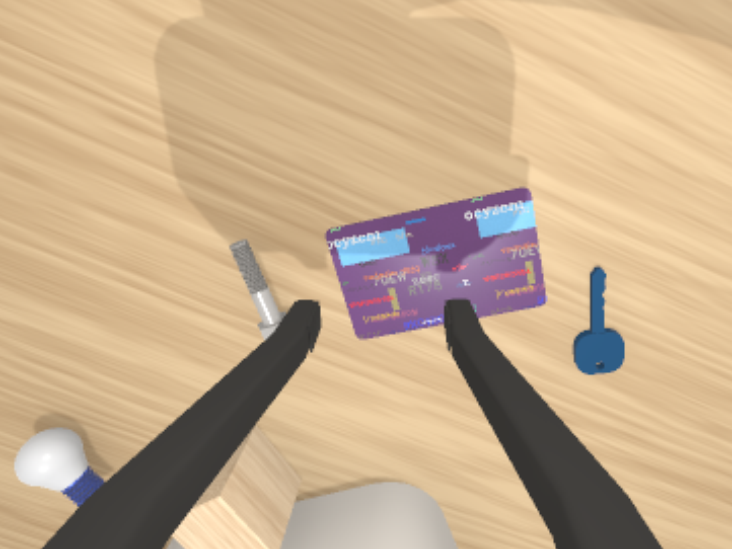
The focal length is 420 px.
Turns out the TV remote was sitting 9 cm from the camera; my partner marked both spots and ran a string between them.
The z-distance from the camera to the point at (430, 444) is 21.8 cm.
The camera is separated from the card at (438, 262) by 17.7 cm.
